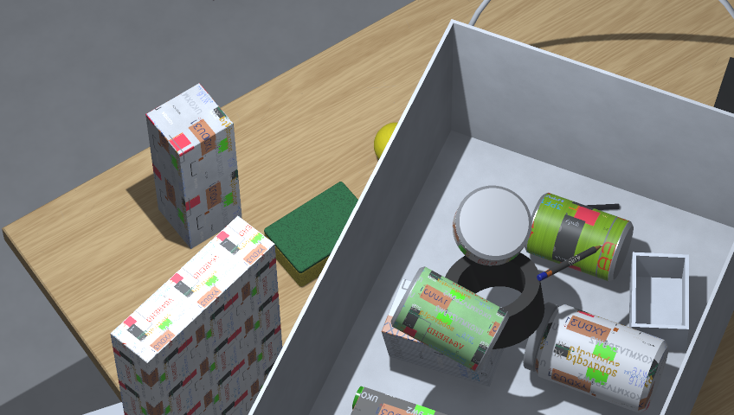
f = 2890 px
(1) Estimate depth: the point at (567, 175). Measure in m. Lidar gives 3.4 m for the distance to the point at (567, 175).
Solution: 3.4 m.
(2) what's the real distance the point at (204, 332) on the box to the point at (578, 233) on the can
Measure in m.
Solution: Roughly 0.51 m.
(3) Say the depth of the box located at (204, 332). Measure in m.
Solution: Roughly 2.98 m.
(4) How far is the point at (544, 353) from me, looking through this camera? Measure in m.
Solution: Roughly 3.19 m.
